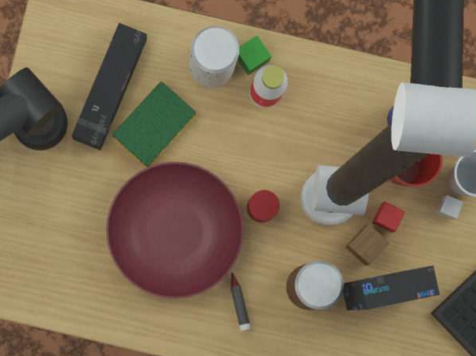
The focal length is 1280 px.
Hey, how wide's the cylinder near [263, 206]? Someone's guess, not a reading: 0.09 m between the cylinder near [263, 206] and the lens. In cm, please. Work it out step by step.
Distance from the camera ≈ 181.8 cm
Endpoints: (251, 217), (274, 195)
Size in the image = √((274 − 251)² + (217 − 195)²) = 32 px
True size = distance from the camera × size in the image / focal length = 181.8 × 32 / 1280 = 4.5 cm
